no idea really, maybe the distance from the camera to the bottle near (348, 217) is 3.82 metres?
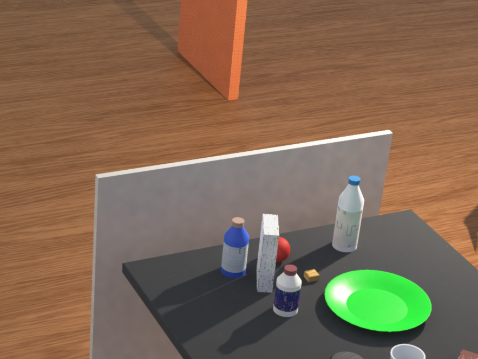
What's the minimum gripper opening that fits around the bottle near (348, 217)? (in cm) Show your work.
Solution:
Distance from the camera ≈ 322.6 cm
Edges: (336, 211), (361, 215)
Apparent size = sqrt((361 - 336)^2 + (215 - 211)^2) = 25 px
Focal length ≈ 1250 px
Real size = distance from the camera * apparent size / focal length = 322.6 * 25 / 1250 = 6.5 cm
